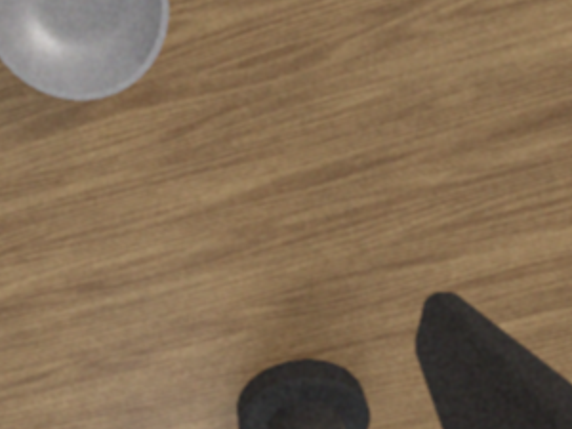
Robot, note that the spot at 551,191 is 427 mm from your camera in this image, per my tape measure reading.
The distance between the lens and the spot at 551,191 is 427 mm.
